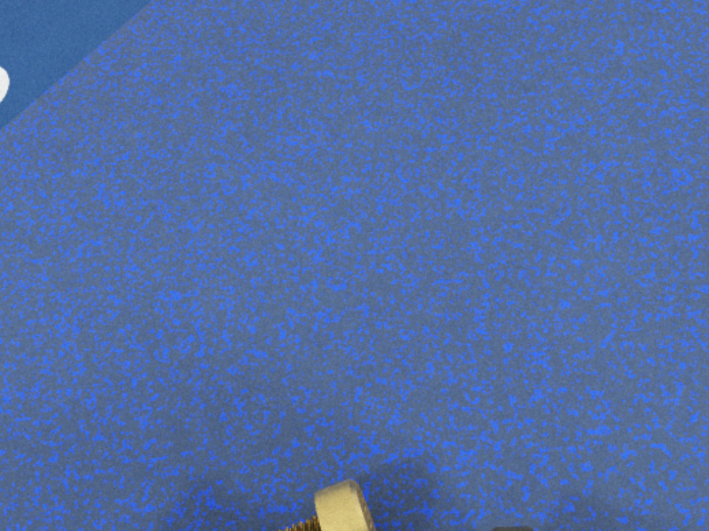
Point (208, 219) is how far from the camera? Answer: Around 0.18 metres.
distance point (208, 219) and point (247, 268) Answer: Around 0.019 metres.
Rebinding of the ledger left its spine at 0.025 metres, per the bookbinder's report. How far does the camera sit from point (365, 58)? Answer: Around 0.196 metres.
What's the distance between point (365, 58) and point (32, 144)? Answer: Around 0.094 metres.
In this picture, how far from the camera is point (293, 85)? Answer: Around 0.196 metres.
